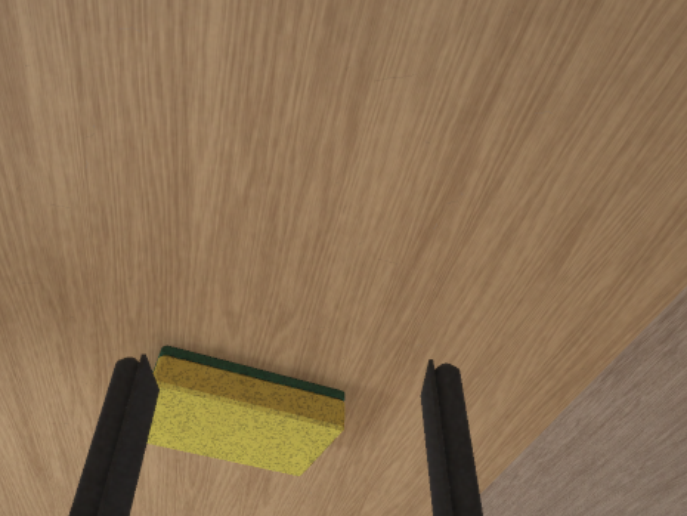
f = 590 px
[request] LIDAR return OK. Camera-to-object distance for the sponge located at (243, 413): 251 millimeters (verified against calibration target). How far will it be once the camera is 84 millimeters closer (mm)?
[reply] 167
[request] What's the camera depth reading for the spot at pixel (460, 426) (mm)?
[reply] 92
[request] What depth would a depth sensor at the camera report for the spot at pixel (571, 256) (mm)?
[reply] 208
